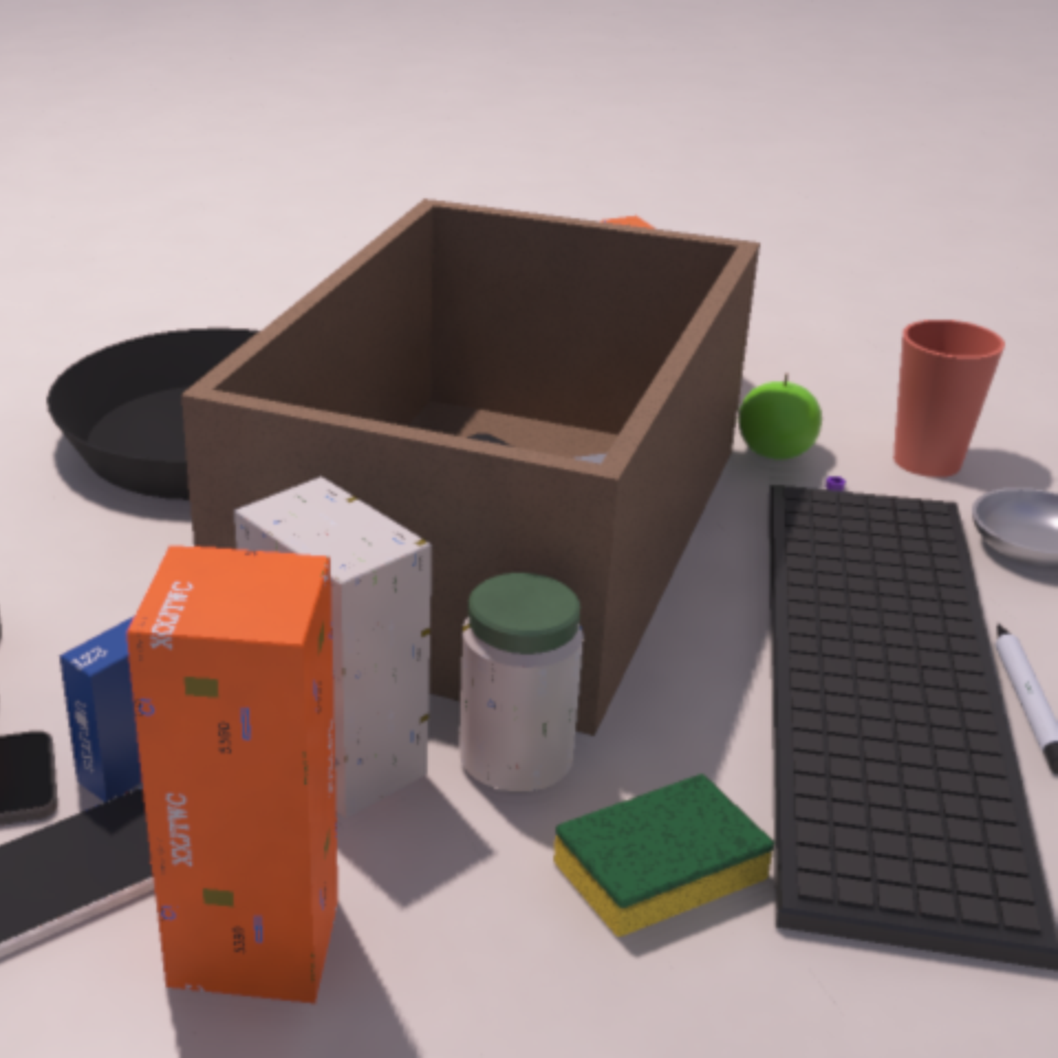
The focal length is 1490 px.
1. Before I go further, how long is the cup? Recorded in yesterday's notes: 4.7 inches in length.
4.7 inches
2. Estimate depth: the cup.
42.5 inches
